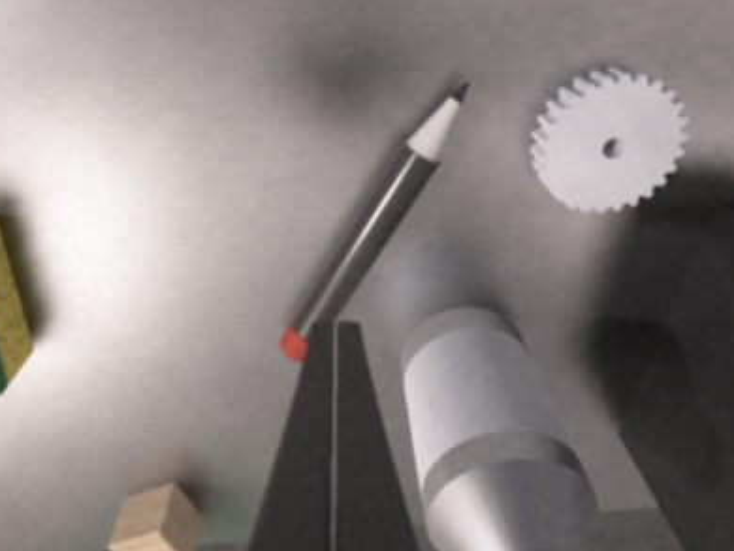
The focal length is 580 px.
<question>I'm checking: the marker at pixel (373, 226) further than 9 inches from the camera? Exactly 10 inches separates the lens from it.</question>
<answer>yes</answer>
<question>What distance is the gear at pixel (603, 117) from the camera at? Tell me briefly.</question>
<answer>The depth is 9 inches.</answer>
